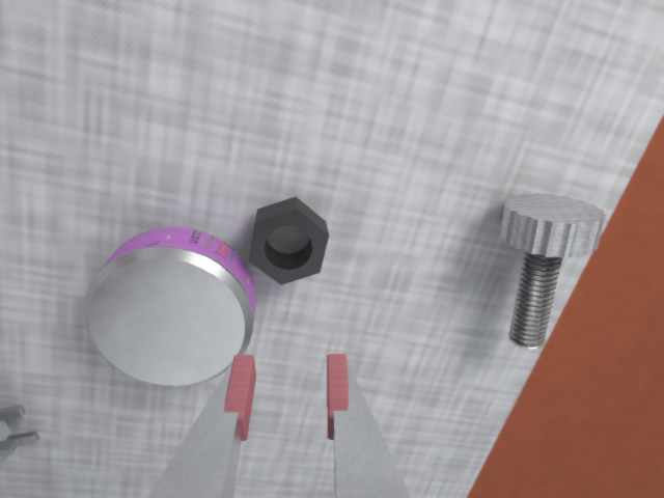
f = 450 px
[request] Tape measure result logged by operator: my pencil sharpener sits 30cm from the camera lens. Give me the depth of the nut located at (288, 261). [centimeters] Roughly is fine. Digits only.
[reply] 25
